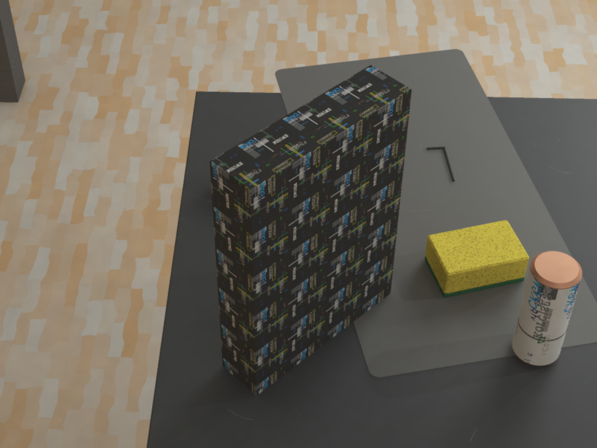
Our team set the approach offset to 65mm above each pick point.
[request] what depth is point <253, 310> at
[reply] I'd say 1061mm.
